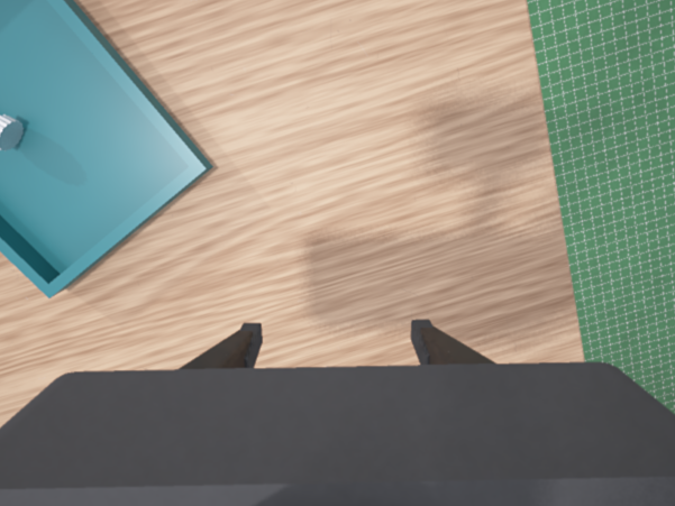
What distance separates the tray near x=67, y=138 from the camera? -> I'd estimate 0.255 metres.
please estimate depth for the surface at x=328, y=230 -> The camera is 0.279 metres from the surface at x=328, y=230.
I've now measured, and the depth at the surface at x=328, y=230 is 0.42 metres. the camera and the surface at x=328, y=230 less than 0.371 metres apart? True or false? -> False
